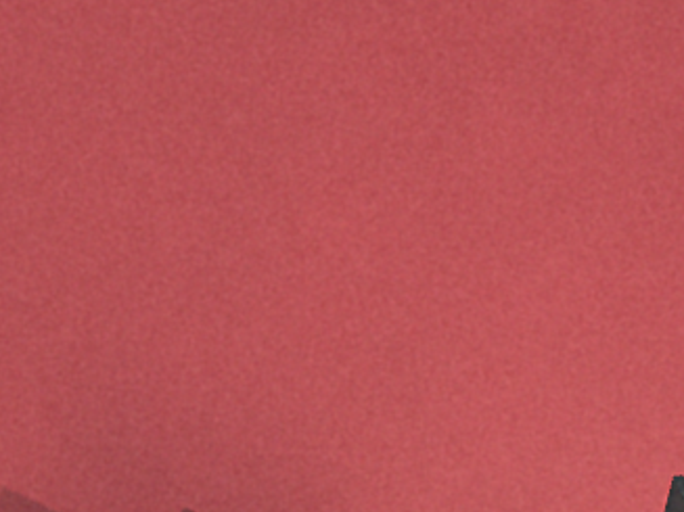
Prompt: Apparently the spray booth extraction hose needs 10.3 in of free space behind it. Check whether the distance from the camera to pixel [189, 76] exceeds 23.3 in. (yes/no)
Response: no

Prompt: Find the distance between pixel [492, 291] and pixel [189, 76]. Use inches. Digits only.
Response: 5.5

